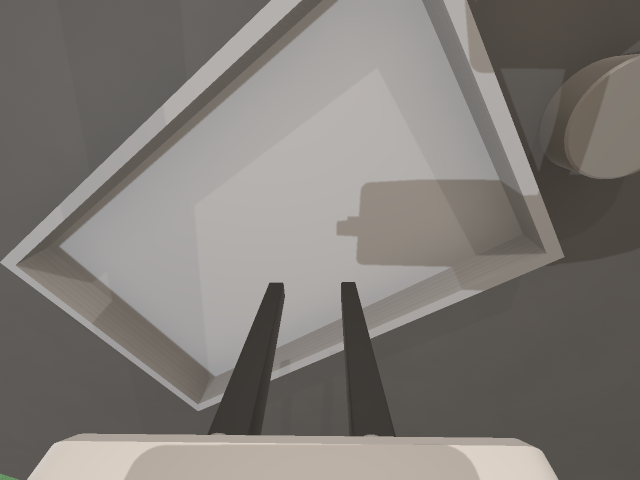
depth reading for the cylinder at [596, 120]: 138 millimetres
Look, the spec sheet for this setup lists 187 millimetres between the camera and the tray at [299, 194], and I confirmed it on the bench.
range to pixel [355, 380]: 93 millimetres
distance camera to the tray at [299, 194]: 187 millimetres
